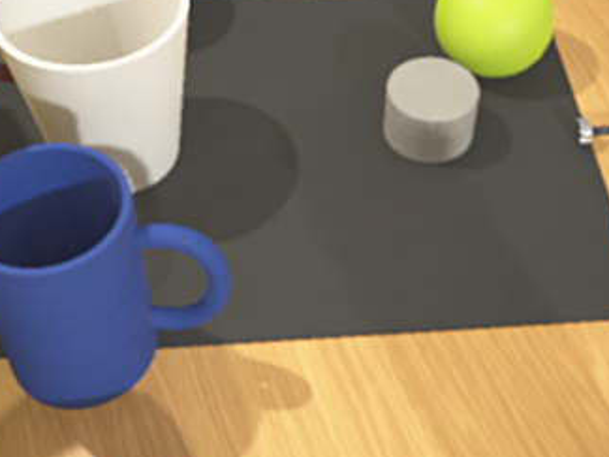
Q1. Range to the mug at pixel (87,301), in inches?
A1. It's about 15.9 inches away.

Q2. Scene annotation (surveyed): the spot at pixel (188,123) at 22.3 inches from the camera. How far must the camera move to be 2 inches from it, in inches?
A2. That comes to 20.3 inches.

